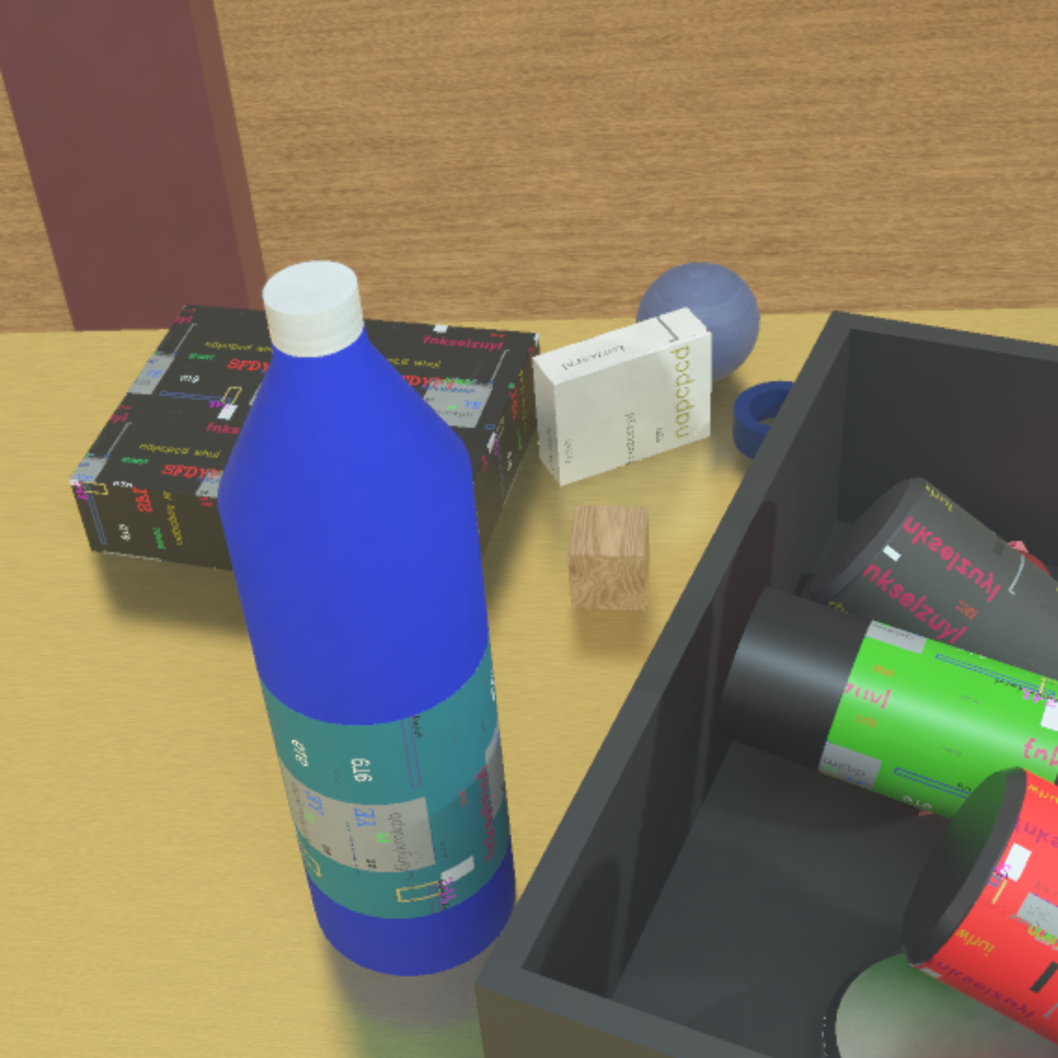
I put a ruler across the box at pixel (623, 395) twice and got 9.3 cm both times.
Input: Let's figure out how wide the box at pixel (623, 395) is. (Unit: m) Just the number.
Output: 0.093
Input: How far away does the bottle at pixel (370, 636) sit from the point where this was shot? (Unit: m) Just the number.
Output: 0.592
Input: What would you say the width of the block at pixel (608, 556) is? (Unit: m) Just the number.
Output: 0.037
